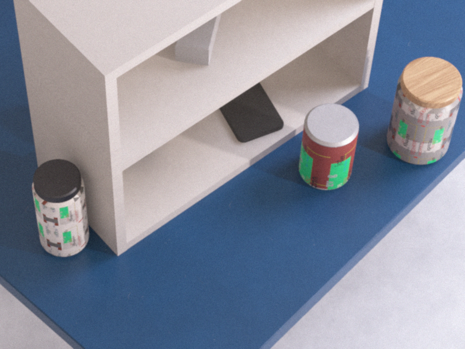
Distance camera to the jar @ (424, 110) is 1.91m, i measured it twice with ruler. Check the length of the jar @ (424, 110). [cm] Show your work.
Distance = 191.0 cm, as given
Edge pixels: (414, 163), (436, 58)
Size in pixels = √((436 - 414)² + (163 - 58)²) = 107 px
Focal length ≈ 1380 px
Actual size = distance · size in pixels / focal length = 191.0 · 107 / 1380 = 14.8 cm
